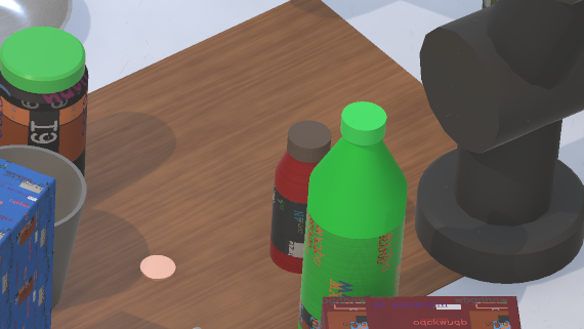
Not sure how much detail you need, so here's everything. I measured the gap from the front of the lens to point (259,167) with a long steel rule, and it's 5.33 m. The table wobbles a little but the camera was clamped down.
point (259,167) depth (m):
5.33
